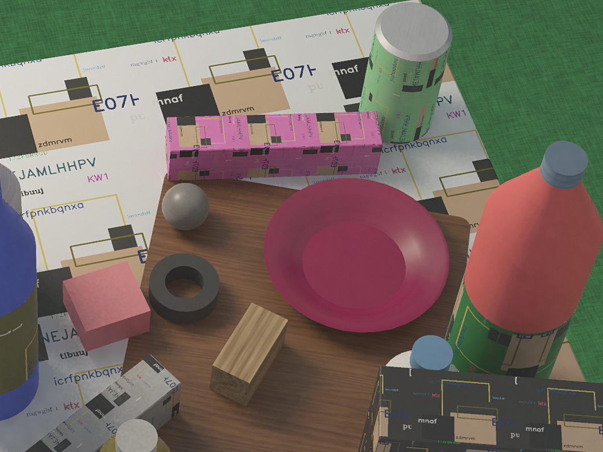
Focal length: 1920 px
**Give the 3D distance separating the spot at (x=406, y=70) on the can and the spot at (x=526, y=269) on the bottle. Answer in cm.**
32

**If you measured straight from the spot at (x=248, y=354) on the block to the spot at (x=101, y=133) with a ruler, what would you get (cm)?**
27

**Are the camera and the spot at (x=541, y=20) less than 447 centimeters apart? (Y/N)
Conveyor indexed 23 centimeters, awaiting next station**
Y.

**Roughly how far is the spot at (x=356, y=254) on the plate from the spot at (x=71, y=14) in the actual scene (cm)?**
134

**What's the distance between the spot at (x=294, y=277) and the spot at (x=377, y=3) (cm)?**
139

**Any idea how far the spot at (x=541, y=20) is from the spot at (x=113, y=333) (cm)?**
155

